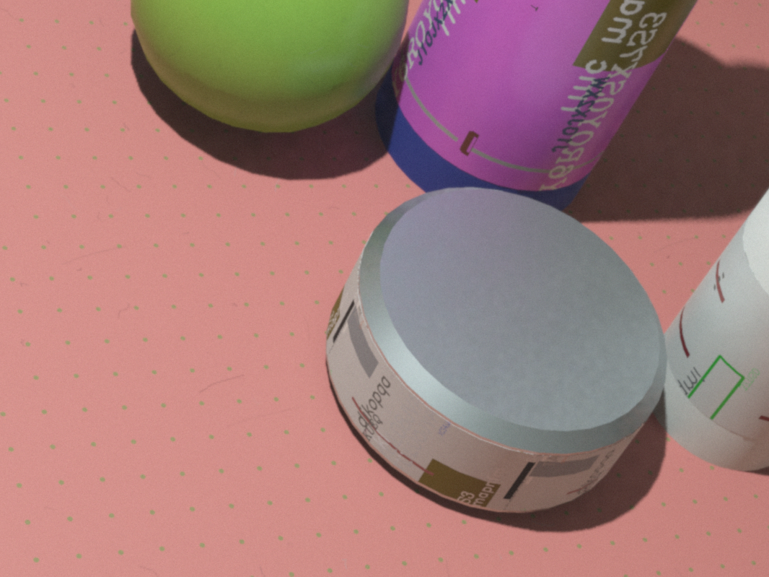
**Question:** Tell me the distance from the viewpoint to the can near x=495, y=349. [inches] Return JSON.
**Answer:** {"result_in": 20.3}

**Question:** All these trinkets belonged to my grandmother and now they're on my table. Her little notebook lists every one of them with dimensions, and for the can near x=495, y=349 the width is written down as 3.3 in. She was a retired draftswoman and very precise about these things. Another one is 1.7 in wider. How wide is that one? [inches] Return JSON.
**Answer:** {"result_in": 5}

